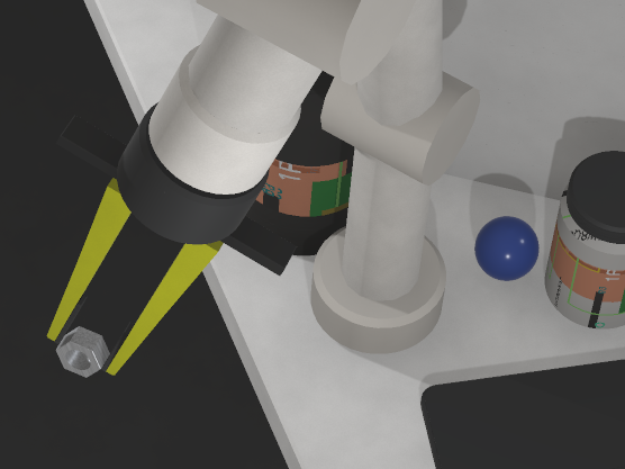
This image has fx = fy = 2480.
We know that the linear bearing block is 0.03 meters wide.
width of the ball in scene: 0.04 meters
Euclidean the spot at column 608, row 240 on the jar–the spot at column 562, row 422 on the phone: 0.11 meters
